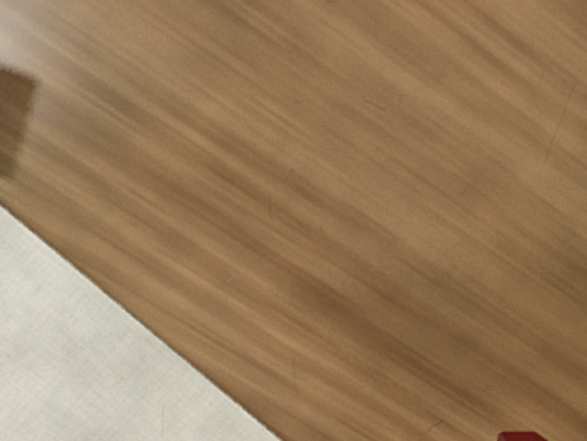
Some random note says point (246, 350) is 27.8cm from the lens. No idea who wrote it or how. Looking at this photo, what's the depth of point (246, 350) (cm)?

About 23.6 cm

